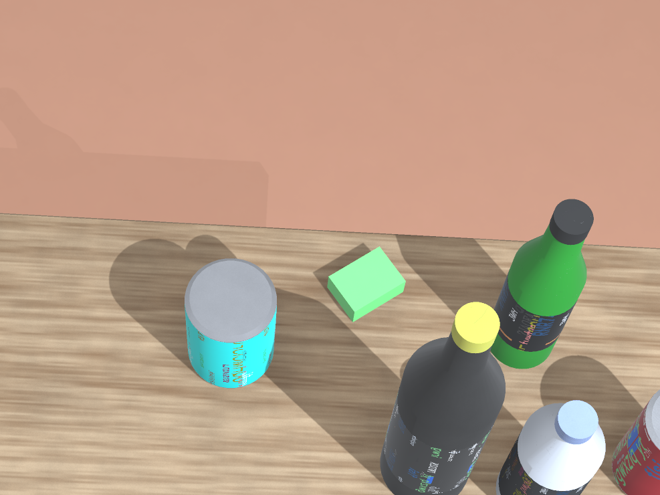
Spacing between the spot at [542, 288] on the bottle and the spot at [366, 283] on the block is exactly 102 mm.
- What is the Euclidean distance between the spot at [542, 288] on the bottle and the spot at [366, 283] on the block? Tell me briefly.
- 102 mm
